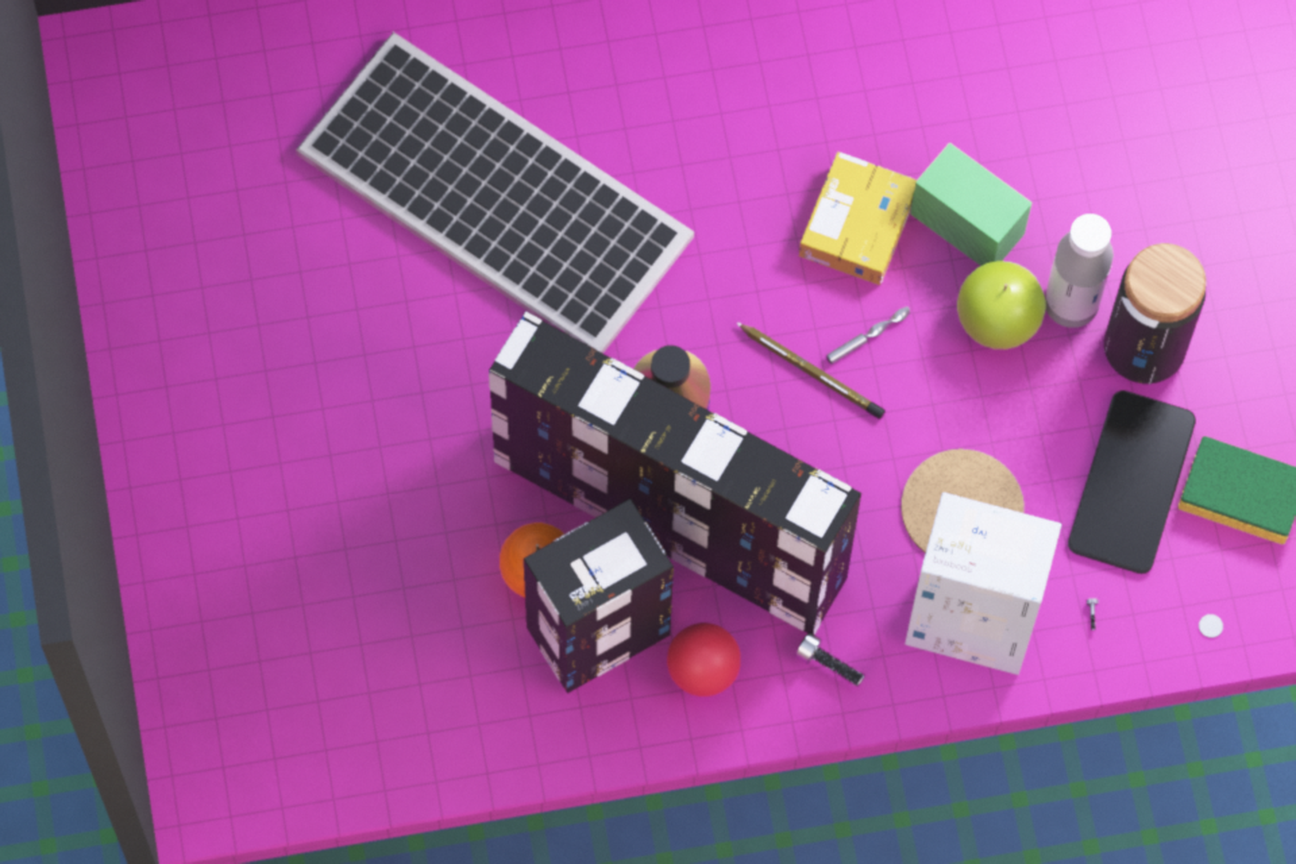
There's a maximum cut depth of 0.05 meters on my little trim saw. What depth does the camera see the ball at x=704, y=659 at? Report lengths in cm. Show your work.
Physical span ≈ 5.6 cm
Edge pixels: (678, 633), (729, 685)
Span in pixels = √((729 − 678)² + (685 − 633)²) = 73 px
Focal length ≈ 4300 px
Depth = focal length × physical span / span in pixels = 4300 × 5.6 / 73 = 329.9 cm
